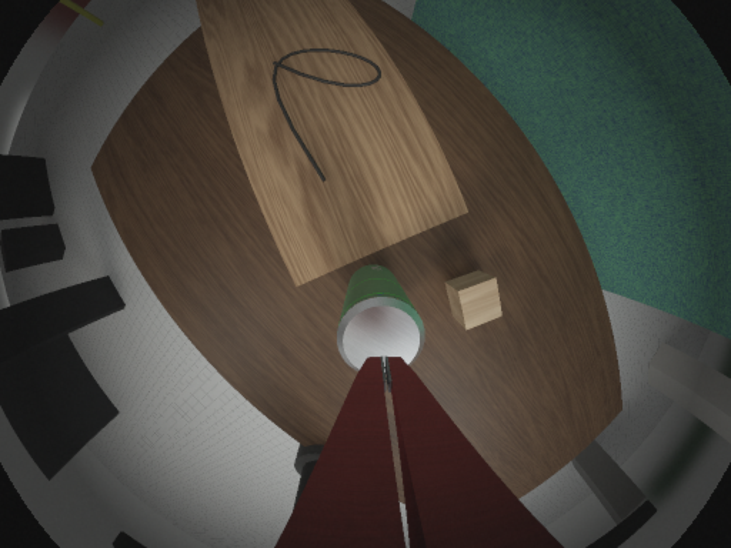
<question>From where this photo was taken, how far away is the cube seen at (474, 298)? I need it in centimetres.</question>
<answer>23.5</answer>
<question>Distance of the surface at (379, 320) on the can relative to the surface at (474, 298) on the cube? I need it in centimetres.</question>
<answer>13.6</answer>
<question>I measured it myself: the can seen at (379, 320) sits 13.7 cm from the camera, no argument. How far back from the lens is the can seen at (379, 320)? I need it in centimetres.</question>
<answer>13.7</answer>
